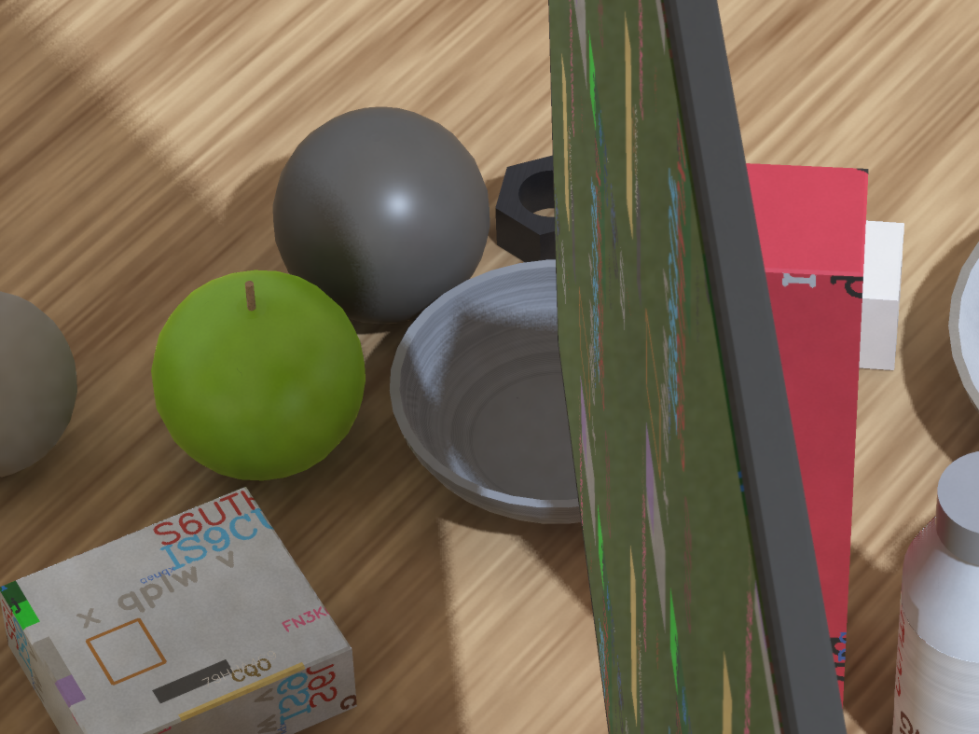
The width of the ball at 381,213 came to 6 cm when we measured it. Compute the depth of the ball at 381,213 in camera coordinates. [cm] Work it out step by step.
Actual size ≈ 6.0 cm (as stated)
Opposite edges: (296, 147), (469, 277)
Size in the image = √((469 - 296)² + (277 - 147)²) = 216 px
Focal length ≈ 4310 px
Depth = focal length · actual size / size in the image = 4310 · 6.0 / 216 = 119.7 cm
